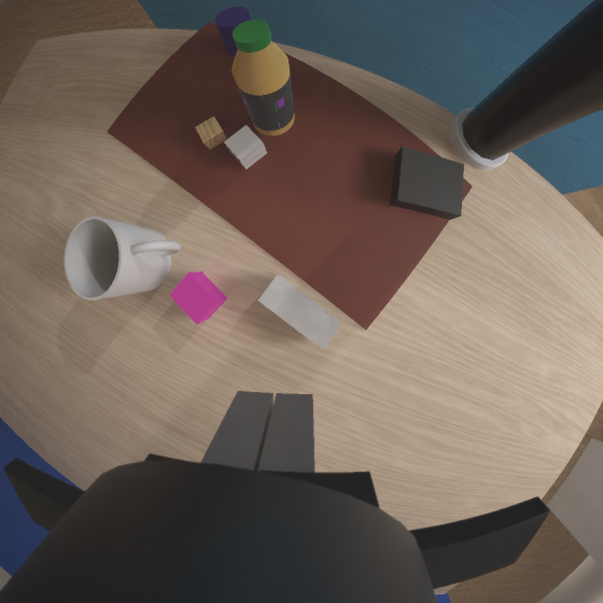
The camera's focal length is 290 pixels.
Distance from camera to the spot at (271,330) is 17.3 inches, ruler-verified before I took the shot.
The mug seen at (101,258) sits 14.9 inches from the camera.
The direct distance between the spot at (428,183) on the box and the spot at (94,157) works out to 22.9 inches.
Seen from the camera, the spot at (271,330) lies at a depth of 17.3 inches.
